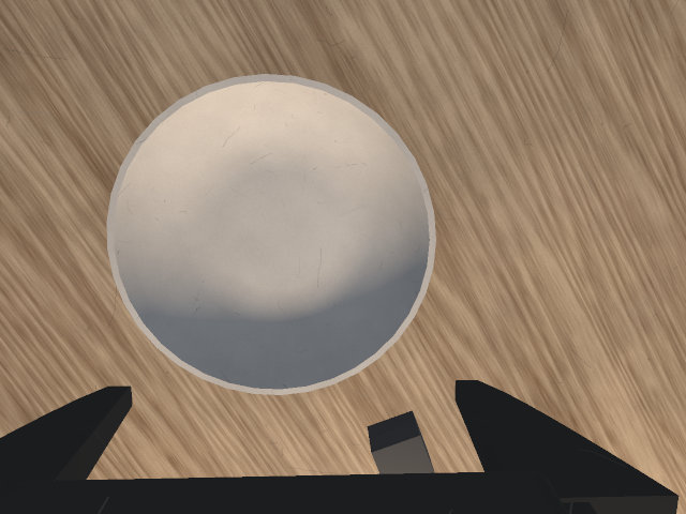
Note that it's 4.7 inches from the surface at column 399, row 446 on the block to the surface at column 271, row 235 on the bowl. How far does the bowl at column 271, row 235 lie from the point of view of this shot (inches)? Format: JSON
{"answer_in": 11.4}
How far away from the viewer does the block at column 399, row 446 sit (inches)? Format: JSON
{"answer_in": 11.6}
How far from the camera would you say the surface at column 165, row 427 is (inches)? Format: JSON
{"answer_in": 12.4}
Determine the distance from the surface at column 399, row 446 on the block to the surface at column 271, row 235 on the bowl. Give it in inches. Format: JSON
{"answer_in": 4.7}
